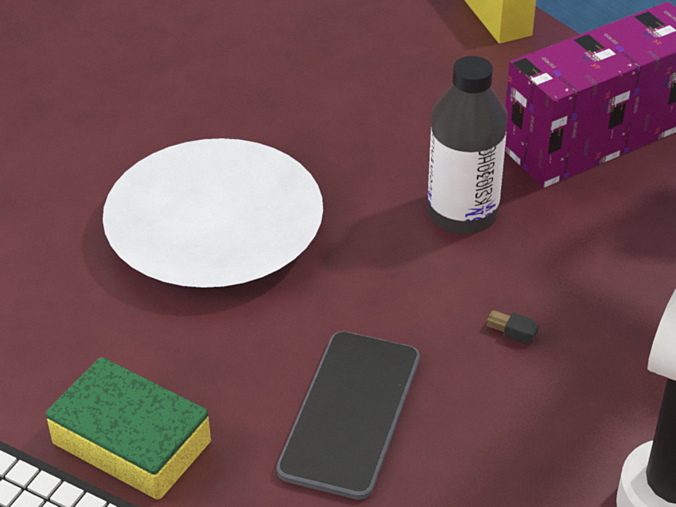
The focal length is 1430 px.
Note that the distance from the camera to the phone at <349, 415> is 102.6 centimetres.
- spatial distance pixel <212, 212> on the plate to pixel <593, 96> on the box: 32.7 centimetres
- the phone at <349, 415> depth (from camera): 102.6 centimetres
